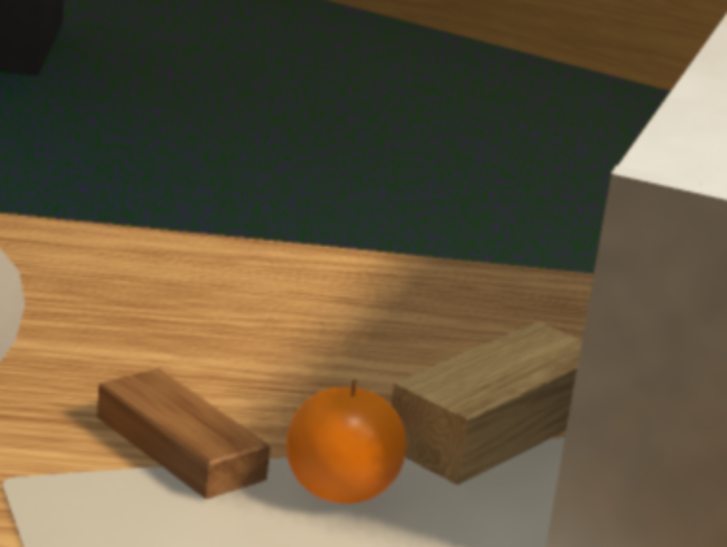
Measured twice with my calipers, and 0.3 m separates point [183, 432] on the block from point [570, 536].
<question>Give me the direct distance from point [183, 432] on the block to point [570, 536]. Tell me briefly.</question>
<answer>Straight line: 0.3 m.</answer>
